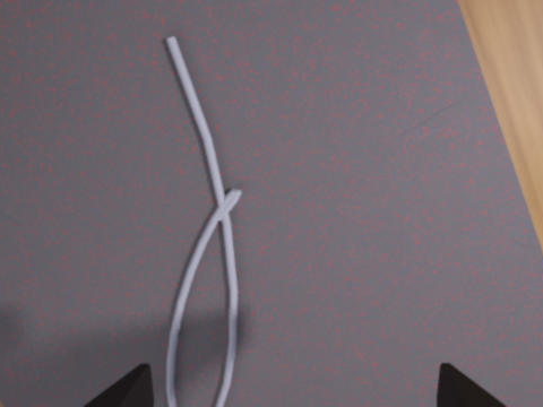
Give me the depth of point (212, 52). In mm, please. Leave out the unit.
207
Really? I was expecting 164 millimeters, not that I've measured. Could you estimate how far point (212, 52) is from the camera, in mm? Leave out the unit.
207
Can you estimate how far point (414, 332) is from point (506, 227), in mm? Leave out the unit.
75
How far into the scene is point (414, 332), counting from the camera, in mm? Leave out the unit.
237
